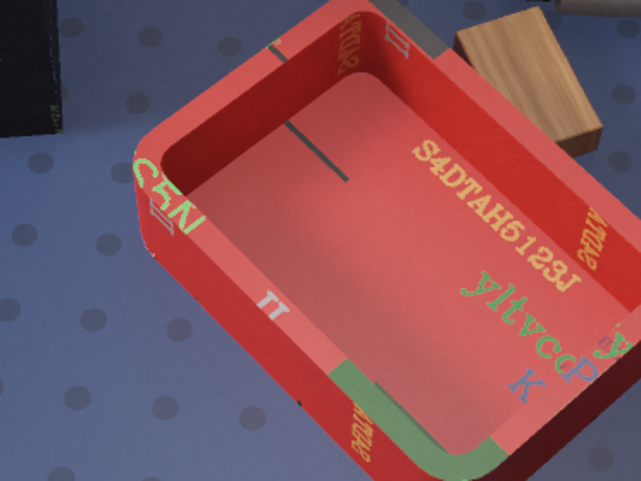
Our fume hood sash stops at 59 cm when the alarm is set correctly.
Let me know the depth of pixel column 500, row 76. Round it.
~50 cm
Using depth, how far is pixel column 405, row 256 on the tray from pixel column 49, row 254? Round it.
~8 cm
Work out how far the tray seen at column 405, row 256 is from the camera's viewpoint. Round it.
~48 cm
